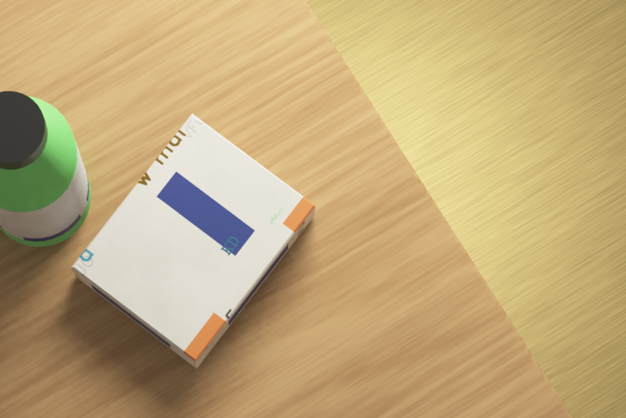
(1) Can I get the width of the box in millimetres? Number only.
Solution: 73
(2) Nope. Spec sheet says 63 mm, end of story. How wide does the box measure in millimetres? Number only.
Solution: 63
